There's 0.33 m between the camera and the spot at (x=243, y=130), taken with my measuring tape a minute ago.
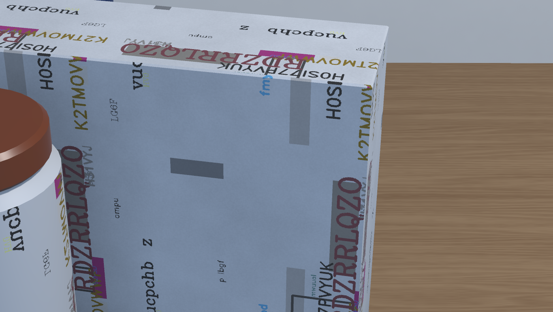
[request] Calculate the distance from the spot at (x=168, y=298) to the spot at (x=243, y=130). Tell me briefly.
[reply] Straight-line distance, the spot at (x=168, y=298) to the spot at (x=243, y=130): 0.08 m.
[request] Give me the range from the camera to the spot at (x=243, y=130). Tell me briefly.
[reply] The range from the camera to the spot at (x=243, y=130) is 0.33 m.
